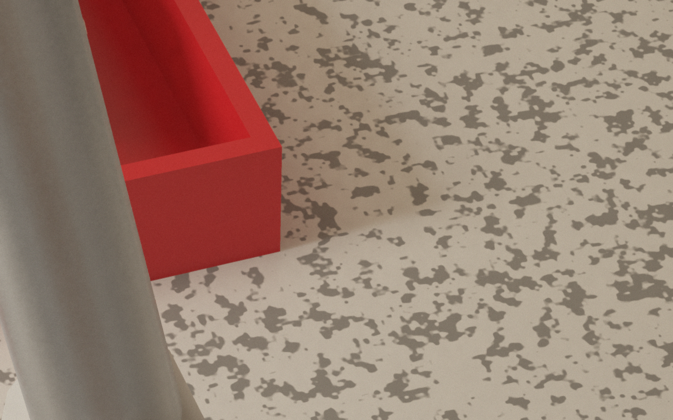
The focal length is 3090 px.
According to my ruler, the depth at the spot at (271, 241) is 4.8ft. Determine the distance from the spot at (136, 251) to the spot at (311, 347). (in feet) I get 1ft.
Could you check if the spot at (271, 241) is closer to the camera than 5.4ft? yes
